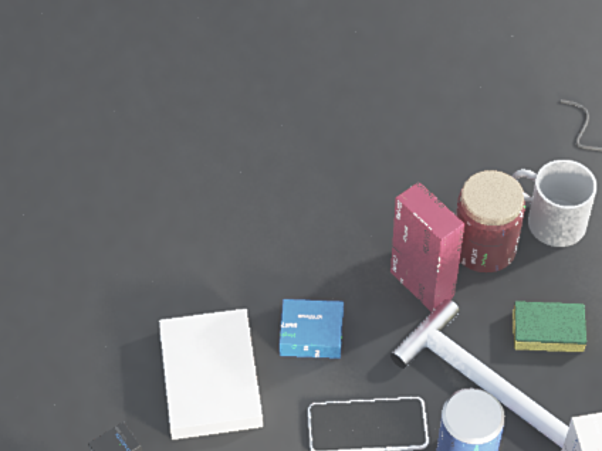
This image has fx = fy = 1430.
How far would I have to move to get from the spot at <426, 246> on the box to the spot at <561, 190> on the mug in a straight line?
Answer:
0.28 m
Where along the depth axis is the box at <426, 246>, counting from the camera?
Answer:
1.8 m
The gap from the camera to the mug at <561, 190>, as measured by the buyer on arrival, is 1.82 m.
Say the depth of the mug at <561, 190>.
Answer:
1.82 m
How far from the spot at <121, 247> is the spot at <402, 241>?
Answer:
0.36 m
